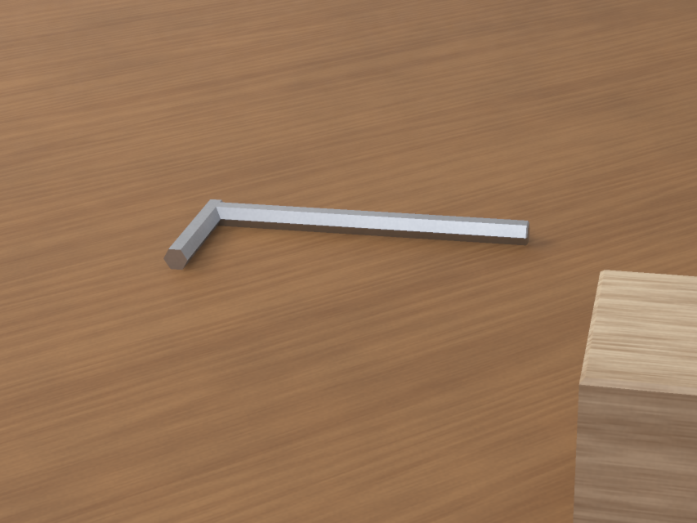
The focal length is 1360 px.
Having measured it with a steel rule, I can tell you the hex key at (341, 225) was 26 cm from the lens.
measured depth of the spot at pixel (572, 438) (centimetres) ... 19.4
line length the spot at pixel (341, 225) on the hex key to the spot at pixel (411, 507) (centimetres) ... 9
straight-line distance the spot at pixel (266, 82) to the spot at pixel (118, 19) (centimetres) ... 8.6
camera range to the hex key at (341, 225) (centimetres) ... 26
